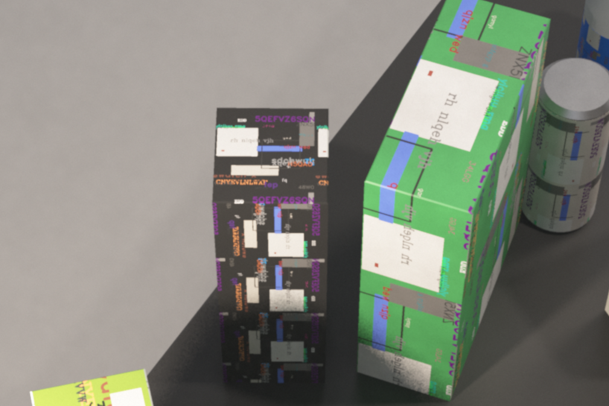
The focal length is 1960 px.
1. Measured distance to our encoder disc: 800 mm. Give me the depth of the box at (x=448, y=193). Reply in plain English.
The camera is separated from the box at (x=448, y=193) by 1130 mm.
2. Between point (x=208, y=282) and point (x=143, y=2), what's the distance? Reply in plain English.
As the crow flies, point (x=208, y=282) to point (x=143, y=2) is 423 mm.
